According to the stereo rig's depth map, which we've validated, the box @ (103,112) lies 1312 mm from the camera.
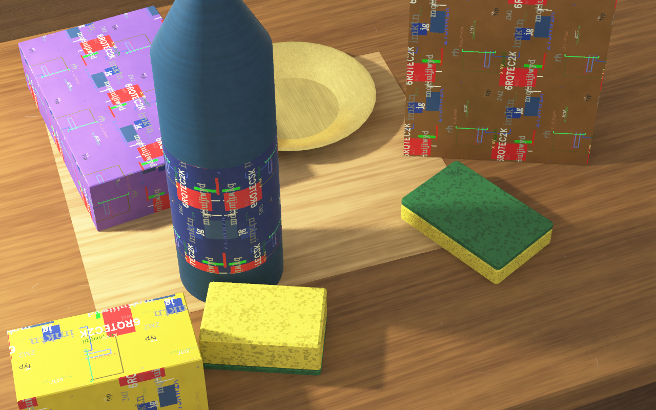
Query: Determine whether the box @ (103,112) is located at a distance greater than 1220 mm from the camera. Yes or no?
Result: yes
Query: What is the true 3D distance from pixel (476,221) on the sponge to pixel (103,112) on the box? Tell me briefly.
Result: Straight line: 394 mm.
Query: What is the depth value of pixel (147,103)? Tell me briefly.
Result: Depth: 1322 mm.
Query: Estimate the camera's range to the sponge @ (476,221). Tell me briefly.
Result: Depth: 1245 mm.
